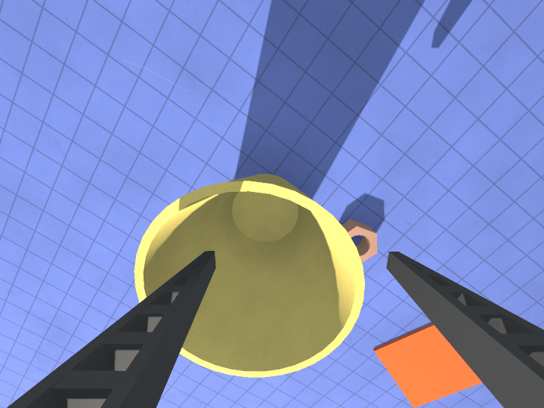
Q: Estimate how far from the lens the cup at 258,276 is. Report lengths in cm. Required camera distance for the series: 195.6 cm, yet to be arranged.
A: Around 12.8 cm
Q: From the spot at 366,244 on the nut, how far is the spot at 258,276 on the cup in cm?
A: Around 8.1 cm
